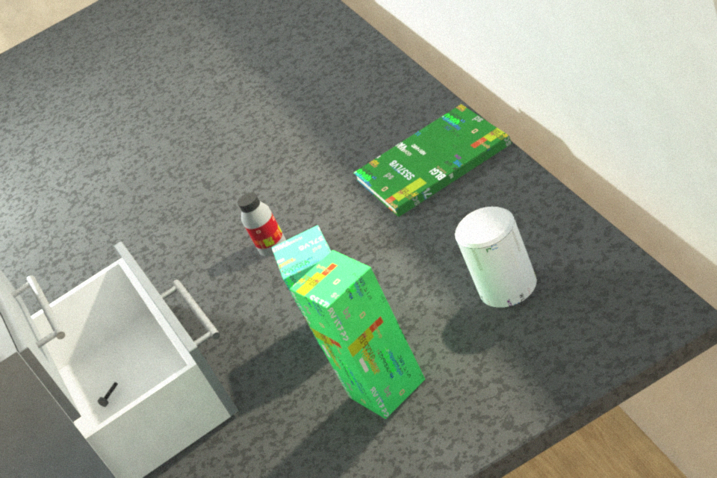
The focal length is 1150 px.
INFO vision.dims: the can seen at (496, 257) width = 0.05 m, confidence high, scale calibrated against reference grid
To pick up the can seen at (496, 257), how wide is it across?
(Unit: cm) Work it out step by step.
Physical span = 5.0 cm, as given
So the width is 5.0 cm.
